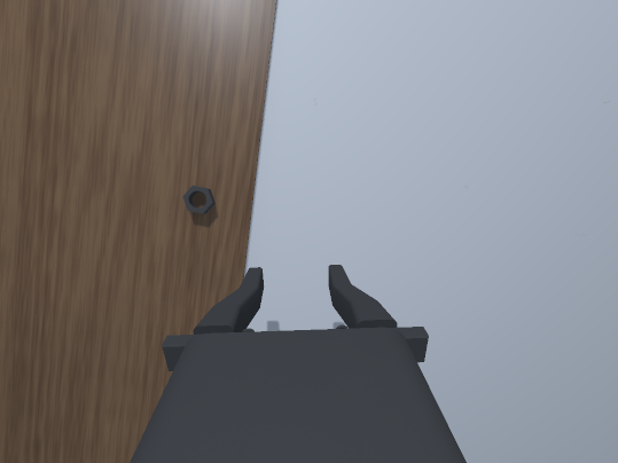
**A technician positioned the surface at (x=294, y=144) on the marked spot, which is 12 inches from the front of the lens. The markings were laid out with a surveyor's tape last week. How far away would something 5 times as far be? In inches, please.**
60 inches

